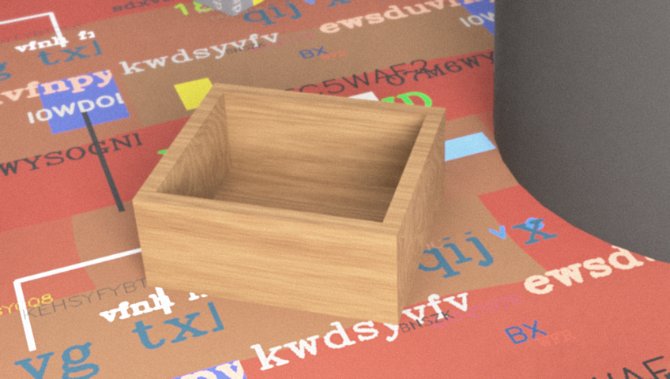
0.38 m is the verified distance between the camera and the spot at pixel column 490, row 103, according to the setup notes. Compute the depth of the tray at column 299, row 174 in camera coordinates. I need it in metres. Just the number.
0.347

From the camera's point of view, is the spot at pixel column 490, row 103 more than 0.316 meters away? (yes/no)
yes

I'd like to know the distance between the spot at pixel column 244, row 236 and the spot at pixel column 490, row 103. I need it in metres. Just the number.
0.121

